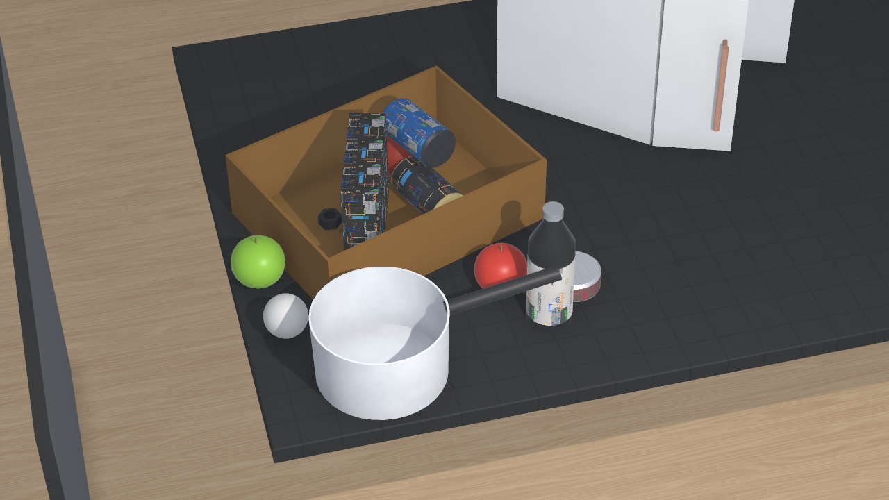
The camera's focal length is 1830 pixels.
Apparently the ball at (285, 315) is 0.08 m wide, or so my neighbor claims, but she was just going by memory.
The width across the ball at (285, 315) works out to 0.07 m.
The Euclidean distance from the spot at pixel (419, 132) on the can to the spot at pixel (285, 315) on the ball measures 0.37 m.
